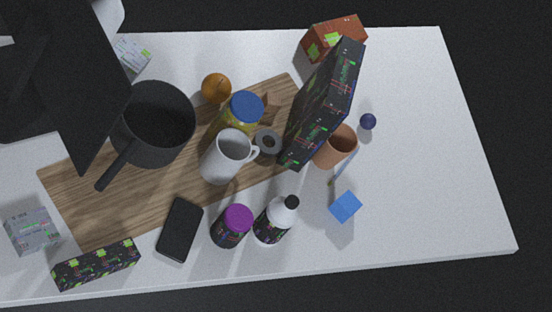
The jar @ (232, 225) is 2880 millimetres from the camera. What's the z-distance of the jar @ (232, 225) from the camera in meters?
In camera coordinates, the jar @ (232, 225) has a depth of 2.88 metres.
